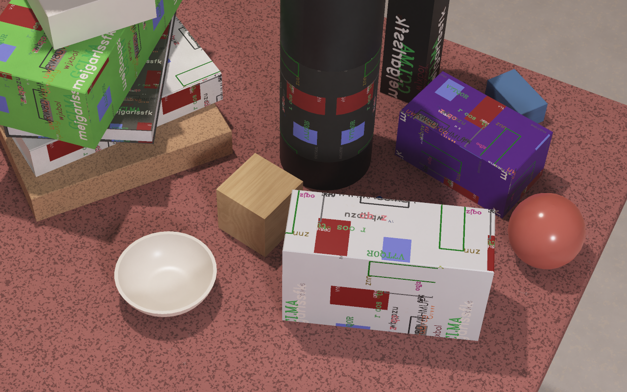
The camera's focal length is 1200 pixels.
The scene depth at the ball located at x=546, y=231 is 102 cm.
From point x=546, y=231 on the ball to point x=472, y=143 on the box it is 11 cm.
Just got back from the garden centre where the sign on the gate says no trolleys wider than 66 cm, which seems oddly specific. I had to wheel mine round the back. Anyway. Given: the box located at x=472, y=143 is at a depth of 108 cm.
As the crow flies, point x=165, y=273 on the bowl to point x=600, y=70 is 147 cm.
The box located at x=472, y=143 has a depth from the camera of 108 cm.
